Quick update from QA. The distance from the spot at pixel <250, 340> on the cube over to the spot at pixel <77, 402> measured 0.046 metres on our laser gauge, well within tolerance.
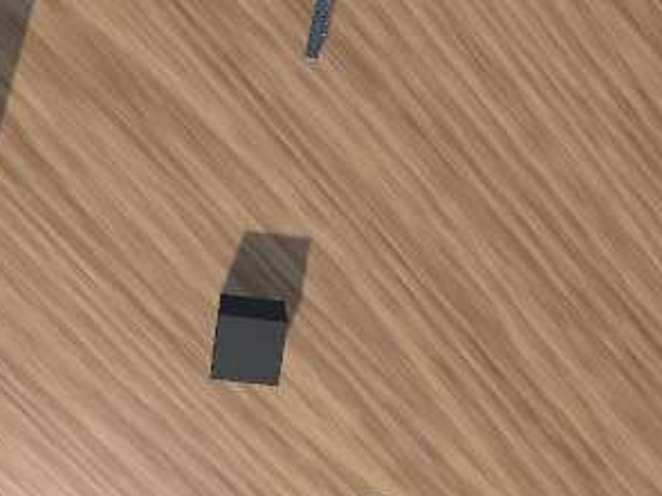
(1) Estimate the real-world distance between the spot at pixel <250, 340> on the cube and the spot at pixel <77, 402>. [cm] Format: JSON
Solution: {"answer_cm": 4.6}
